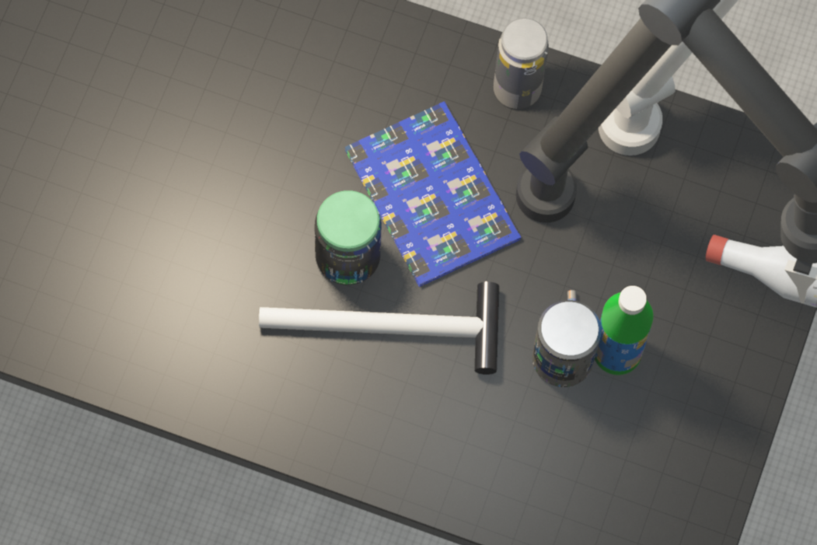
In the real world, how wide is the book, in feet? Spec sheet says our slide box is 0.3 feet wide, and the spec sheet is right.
0.5 feet
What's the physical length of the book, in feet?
0.7 feet
